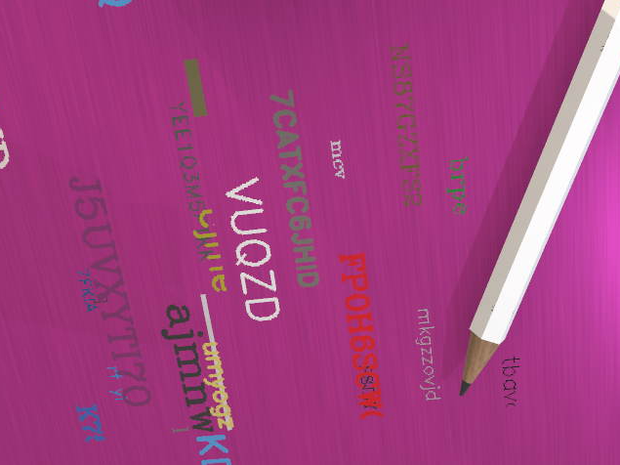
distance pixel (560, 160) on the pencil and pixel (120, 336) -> 4.8 inches
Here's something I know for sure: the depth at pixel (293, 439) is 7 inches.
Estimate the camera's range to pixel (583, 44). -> 5.6 inches
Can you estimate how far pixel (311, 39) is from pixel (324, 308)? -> 2.7 inches
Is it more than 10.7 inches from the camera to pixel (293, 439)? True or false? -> false
